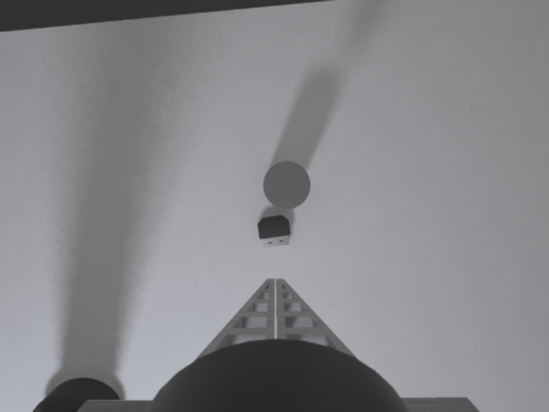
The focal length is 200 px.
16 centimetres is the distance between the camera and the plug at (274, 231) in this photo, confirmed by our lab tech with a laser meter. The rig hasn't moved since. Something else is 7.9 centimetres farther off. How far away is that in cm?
23.9 centimetres
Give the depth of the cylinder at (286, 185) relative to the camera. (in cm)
approx. 12.1 centimetres
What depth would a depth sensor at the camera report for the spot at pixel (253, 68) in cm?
approx. 15.4 centimetres
